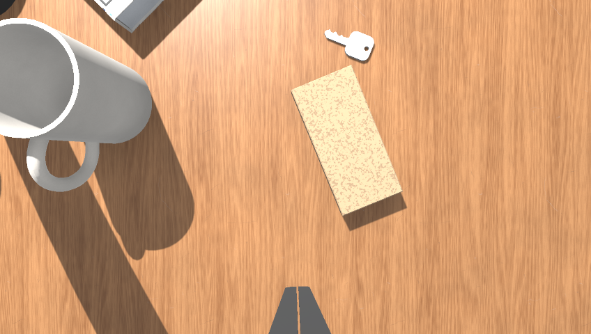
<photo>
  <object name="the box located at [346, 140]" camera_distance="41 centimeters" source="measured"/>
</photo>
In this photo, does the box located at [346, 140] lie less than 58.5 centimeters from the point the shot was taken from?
yep
